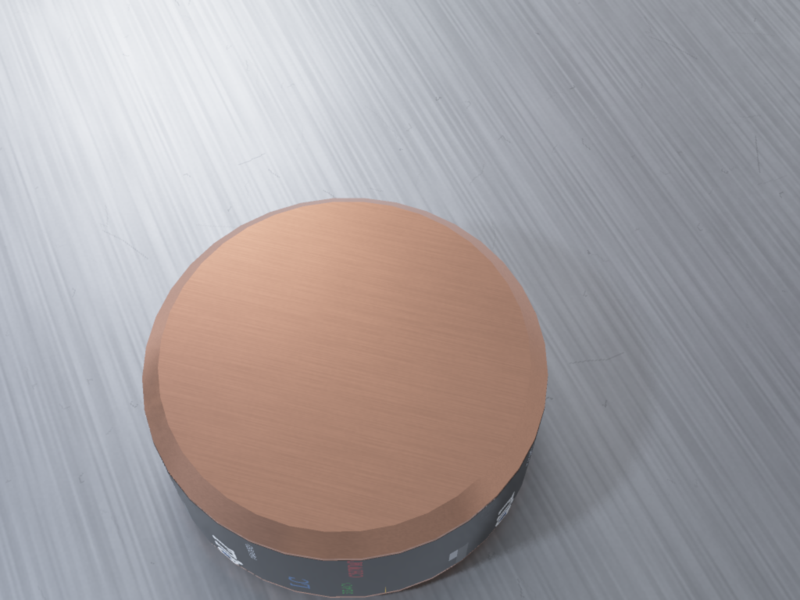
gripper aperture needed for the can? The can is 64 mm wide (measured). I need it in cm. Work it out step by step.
True size ≈ 6.4 cm (your figure)
There's nothing to calculate: the width is 6.4 cm.
